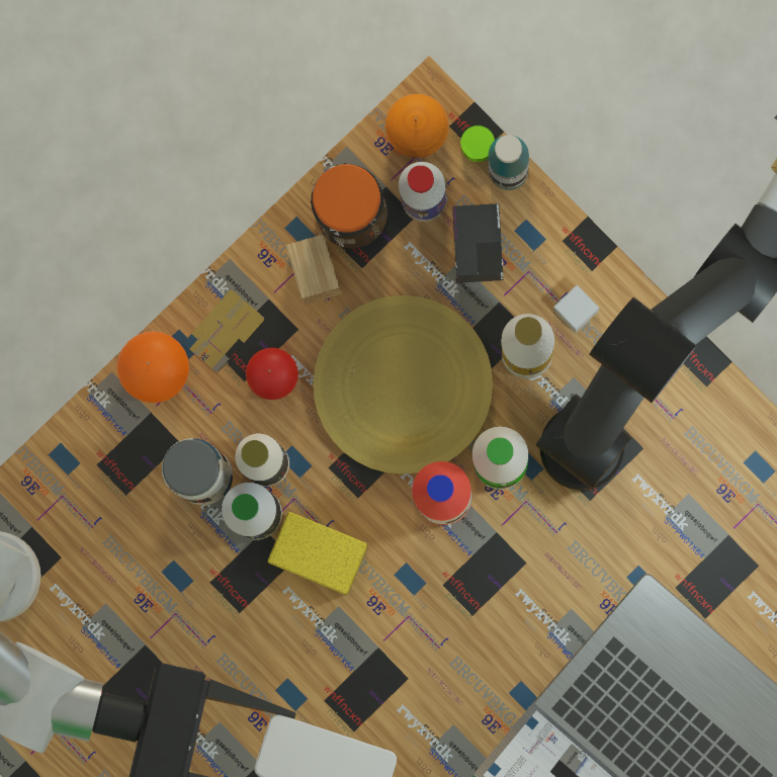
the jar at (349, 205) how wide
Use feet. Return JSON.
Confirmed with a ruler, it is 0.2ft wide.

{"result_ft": 0.2}

